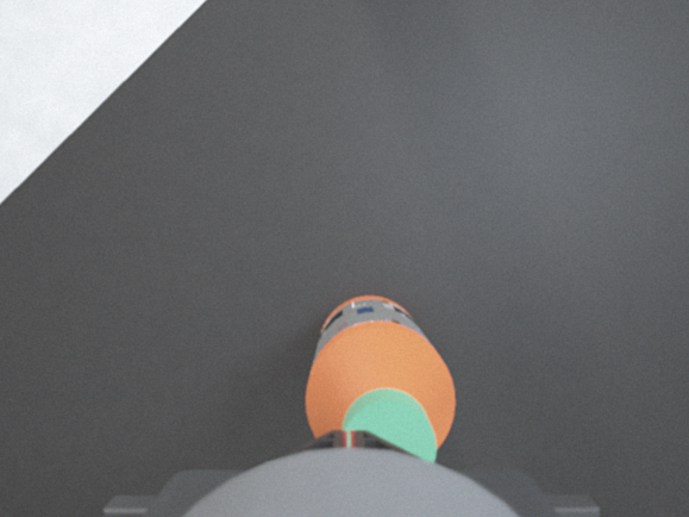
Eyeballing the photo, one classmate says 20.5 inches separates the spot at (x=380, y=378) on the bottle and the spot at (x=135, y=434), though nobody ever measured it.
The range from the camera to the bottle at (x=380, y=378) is 7.2 inches.
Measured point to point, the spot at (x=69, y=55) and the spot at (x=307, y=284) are 34.6 inches apart.
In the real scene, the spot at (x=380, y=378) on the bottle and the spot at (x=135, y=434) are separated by 7.8 inches, point to point.
